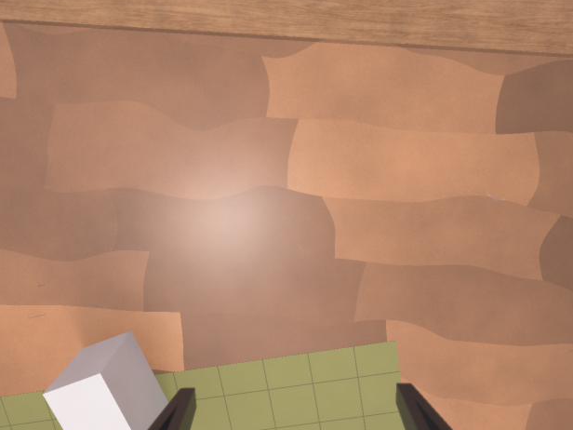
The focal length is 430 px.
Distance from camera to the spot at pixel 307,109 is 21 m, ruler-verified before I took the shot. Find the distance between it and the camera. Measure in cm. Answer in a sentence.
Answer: It looks closer to 21.2 centimetres, so I'd double-check that 21 m.
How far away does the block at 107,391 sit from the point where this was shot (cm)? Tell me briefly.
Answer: About 20.1 centimetres.
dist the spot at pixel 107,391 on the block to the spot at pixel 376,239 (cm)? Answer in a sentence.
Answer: It's about 14.9 centimetres.
